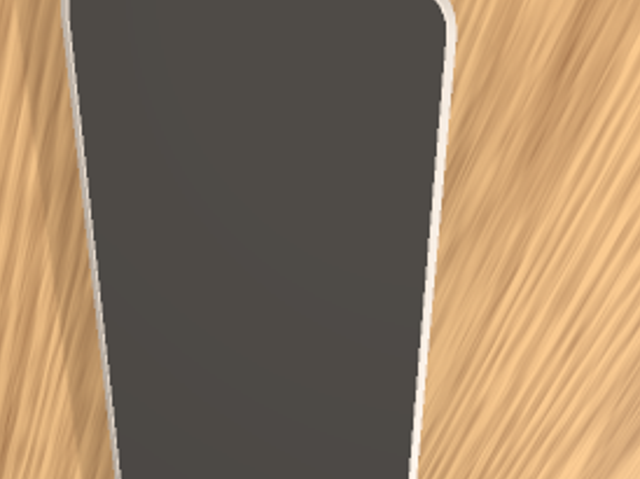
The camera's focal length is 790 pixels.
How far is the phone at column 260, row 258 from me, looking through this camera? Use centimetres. about 16.4 cm
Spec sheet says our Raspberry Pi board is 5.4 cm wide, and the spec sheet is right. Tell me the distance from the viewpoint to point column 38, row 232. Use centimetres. about 17.5 cm
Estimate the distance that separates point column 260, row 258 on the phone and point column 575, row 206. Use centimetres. about 6.7 cm
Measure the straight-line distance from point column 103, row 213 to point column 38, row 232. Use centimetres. about 2 cm
